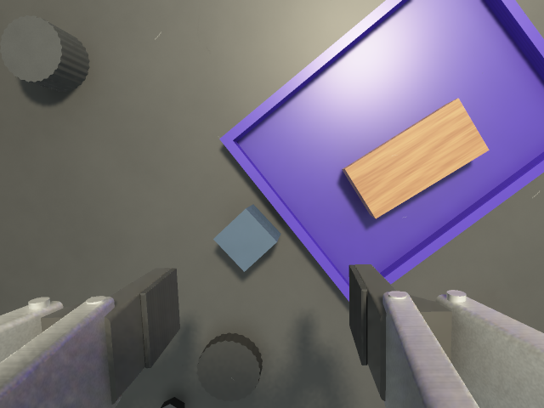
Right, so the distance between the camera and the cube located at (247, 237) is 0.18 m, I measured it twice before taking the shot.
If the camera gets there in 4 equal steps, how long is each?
0.045 m.
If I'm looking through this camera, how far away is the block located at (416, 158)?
Roughly 0.17 m.
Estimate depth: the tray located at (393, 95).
Roughly 0.185 m.
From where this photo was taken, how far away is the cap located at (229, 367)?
Roughly 0.203 m.
